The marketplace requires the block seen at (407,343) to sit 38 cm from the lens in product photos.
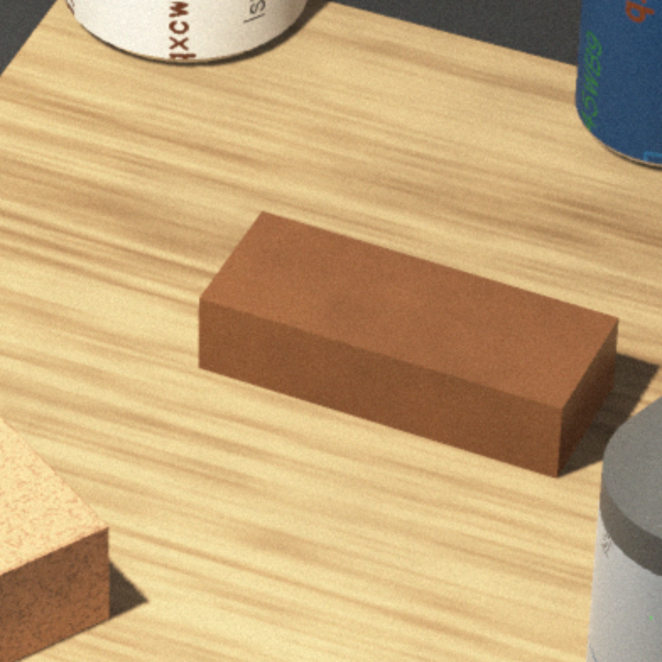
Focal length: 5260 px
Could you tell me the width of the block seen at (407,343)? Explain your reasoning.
Depth: about 159.9 cm
Opposite edges: (381, 423), (430, 263)
Apparent size = sqrt((430 - 381)^2 + (423 - 263)^2) = 167 px
True size = depth * apparent size / focal length = 159.9 * 167 / 5260 = 5.1 cm
